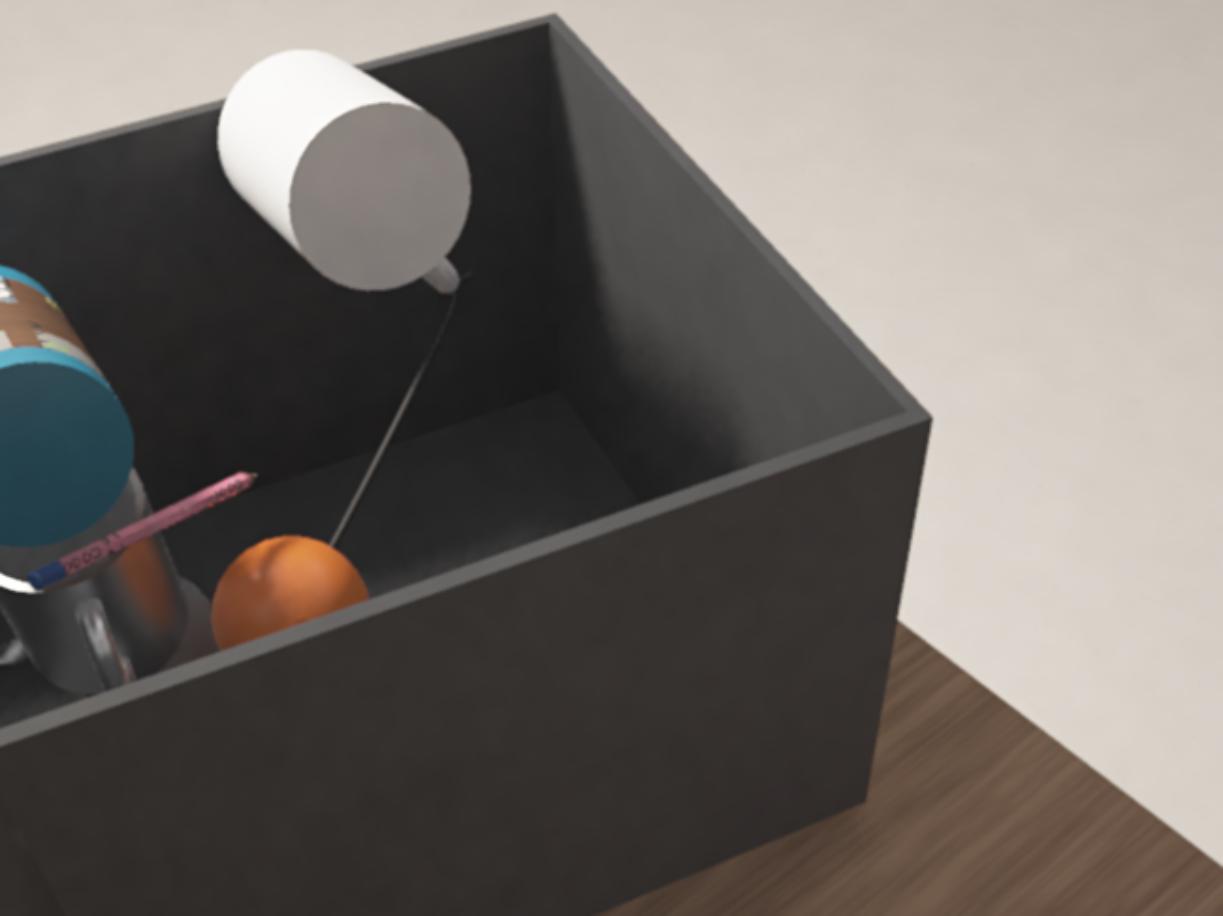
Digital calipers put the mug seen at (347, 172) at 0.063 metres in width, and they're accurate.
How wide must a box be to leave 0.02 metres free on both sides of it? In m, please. 0.103 metres
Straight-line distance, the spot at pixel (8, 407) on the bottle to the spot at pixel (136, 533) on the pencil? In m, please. 0.075 metres
